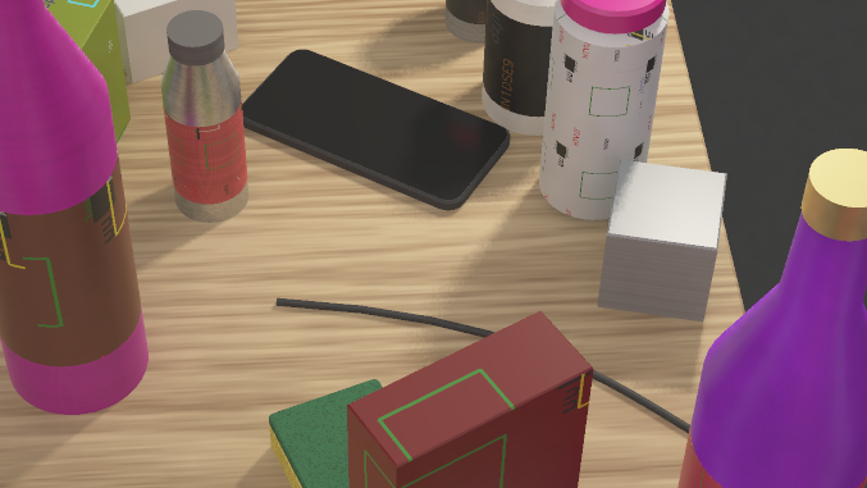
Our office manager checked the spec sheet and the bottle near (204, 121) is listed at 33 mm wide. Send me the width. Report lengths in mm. That's given as 33 mm.
